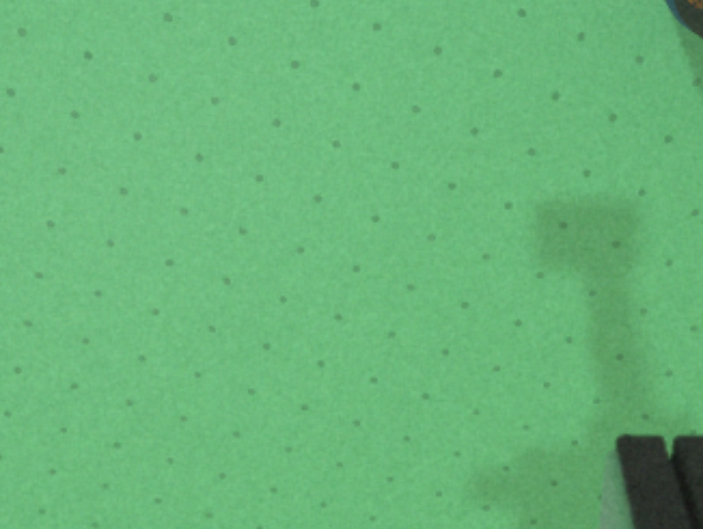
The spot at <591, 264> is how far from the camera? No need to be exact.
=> 32 centimetres
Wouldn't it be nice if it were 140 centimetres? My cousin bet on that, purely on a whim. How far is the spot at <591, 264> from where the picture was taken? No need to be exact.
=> 32 centimetres
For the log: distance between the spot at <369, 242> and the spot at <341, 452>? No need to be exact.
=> 10 centimetres
